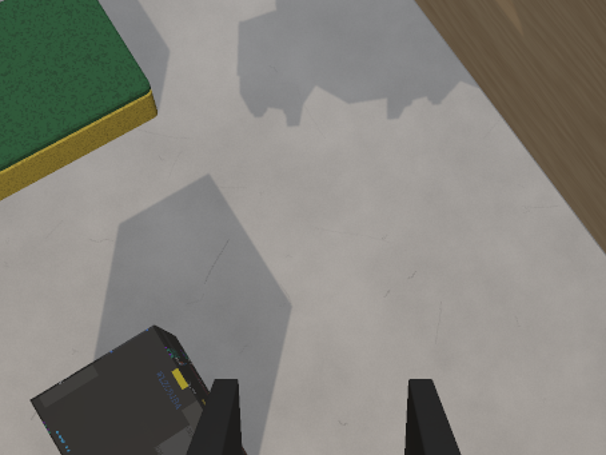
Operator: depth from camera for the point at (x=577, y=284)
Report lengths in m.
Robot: It's roughly 0.359 m from the lens.
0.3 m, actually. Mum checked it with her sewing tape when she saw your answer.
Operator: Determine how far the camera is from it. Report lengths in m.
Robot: Depth: 0.3 m.
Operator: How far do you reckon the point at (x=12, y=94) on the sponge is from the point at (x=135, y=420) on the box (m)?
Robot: I get 0.141 m.
